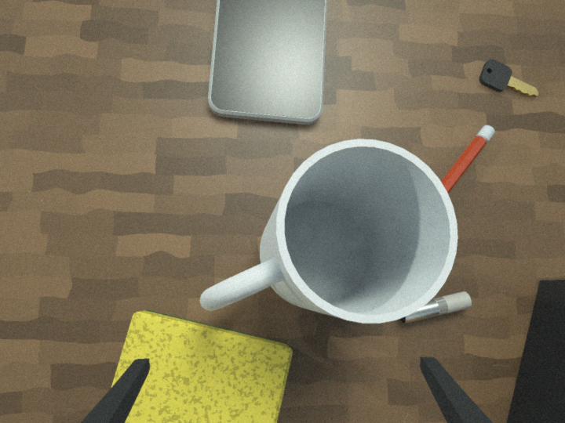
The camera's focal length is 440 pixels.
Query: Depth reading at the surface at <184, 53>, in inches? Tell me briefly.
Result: 11.4 inches from the camera.
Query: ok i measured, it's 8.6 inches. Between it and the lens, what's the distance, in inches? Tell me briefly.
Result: Using the given value, 8.6 inches.
